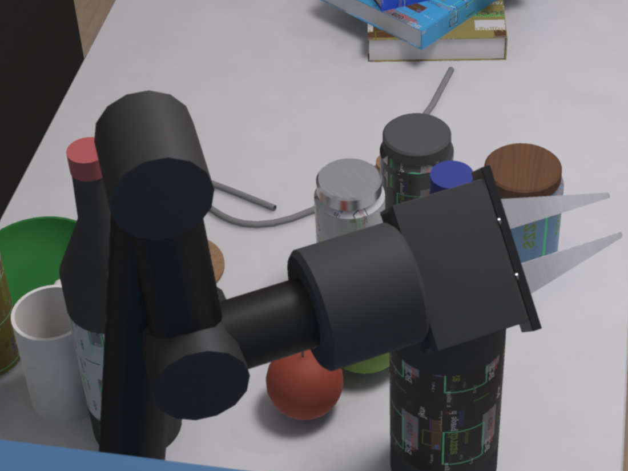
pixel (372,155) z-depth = 151.6 cm
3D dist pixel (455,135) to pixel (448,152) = 22.4 cm
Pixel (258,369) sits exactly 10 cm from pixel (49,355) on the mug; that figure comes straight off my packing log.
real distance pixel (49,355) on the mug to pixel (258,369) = 10 cm
